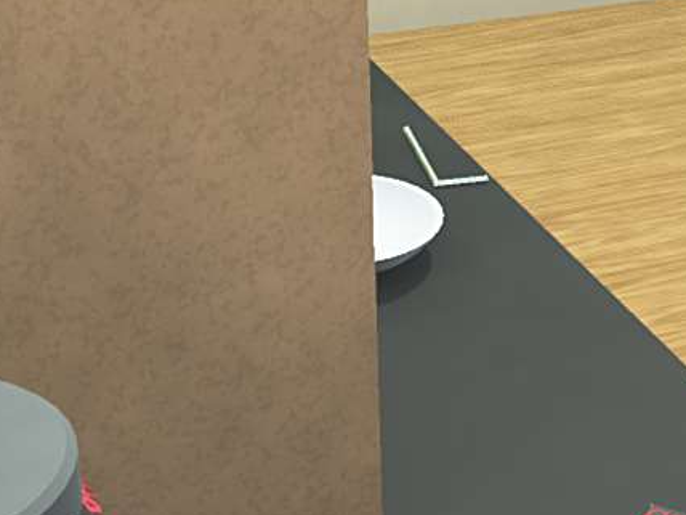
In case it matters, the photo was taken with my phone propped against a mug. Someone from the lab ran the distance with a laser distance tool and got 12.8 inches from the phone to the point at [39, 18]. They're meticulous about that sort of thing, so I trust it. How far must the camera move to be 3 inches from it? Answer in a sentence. Going by the figure you gave, it's 9.8 inches.
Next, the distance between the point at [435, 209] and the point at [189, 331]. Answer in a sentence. A string stretched from the point at [435, 209] to the point at [189, 331] would measure 8.6 inches.
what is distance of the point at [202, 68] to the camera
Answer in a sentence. The point at [202, 68] has a depth from the camera of 13.7 inches.
